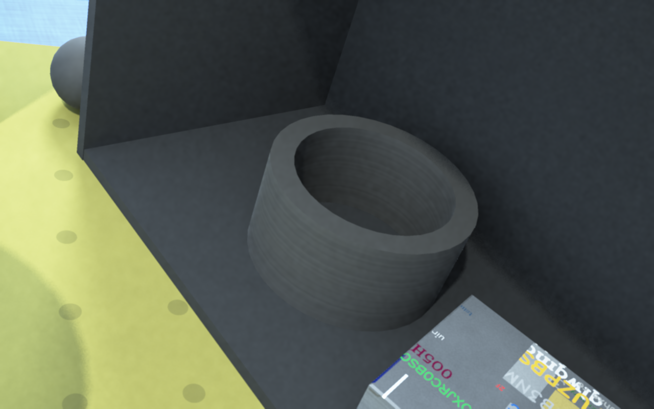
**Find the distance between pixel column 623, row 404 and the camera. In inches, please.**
12.7

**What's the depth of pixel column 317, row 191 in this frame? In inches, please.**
14.5

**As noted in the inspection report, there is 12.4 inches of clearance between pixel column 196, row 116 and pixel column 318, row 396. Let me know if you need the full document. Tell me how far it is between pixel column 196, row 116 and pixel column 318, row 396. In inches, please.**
12.4

